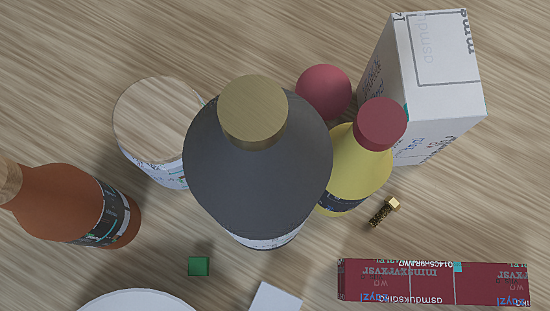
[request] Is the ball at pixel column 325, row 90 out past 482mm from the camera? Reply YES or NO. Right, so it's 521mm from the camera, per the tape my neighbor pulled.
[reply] YES.
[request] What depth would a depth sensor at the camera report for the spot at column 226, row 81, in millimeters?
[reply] 594
